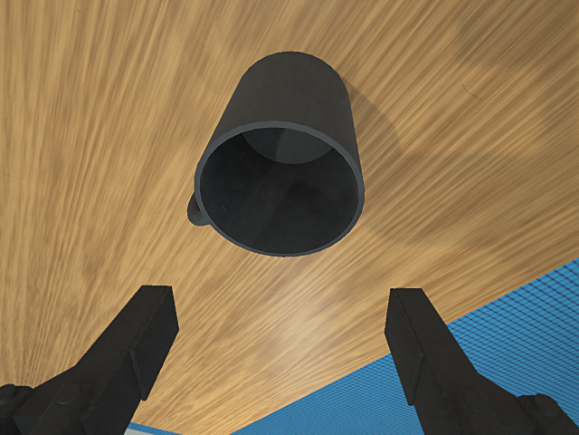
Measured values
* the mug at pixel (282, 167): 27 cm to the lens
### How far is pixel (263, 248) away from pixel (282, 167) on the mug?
approximately 9.2 cm

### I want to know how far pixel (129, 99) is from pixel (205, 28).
approximately 8.3 cm

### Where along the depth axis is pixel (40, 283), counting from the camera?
approximately 42.5 cm

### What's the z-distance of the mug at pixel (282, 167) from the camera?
27 cm

